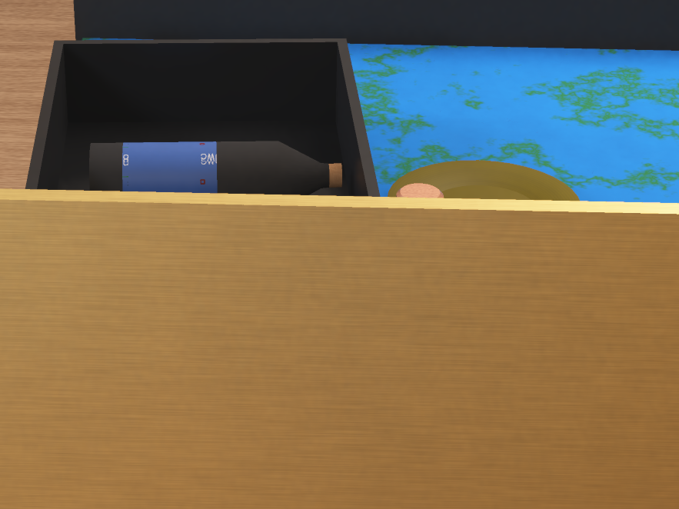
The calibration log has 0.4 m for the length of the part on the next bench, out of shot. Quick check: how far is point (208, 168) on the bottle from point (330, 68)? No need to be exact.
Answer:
About 0.3 m
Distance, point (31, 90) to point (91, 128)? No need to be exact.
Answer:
About 2.1 m
